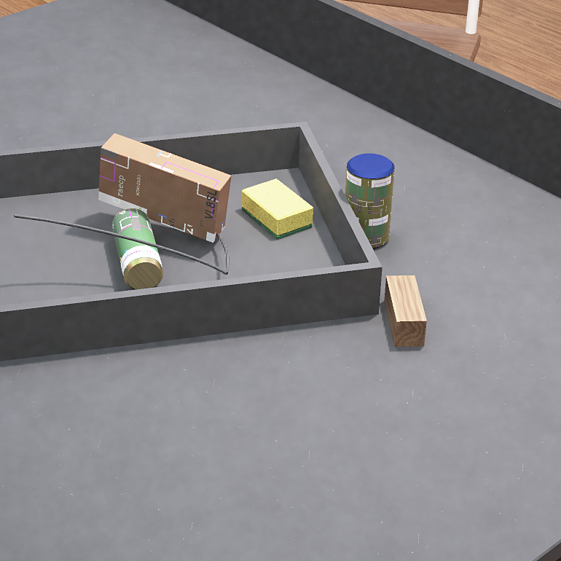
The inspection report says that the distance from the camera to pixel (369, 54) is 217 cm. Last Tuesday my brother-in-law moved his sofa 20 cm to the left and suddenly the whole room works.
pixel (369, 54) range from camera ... 217 cm.
